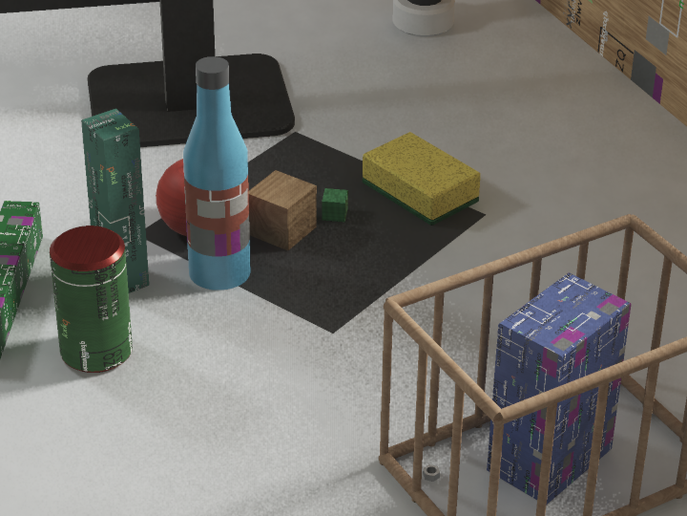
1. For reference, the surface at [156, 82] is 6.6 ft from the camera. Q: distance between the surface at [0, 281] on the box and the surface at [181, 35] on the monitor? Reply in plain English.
From the surface at [0, 281] on the box to the surface at [181, 35] on the monitor it is 1.3 ft.
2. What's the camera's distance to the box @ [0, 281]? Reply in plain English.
Along the camera's viewing axis, the box @ [0, 281] is 5.4 ft out.
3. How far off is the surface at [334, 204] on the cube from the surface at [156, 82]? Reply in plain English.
As the crow flies, the surface at [334, 204] on the cube to the surface at [156, 82] is 1.1 ft.
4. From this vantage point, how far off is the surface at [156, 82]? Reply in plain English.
The distance between the lens and the surface at [156, 82] is 6.6 ft.
